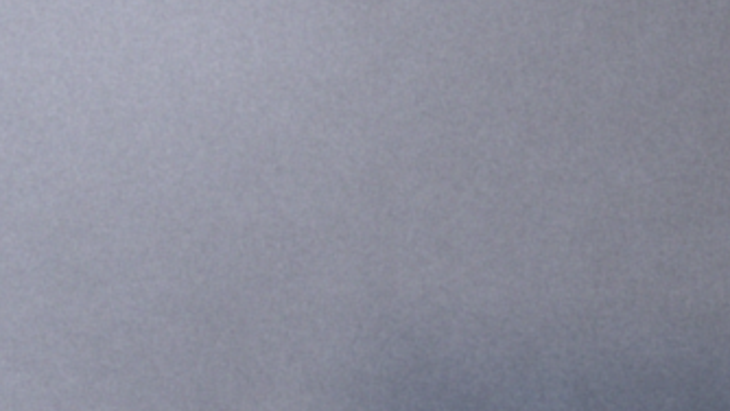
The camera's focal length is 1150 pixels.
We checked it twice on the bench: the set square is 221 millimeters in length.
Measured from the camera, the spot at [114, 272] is 130 millimeters away.
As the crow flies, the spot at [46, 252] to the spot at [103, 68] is 23 millimeters.
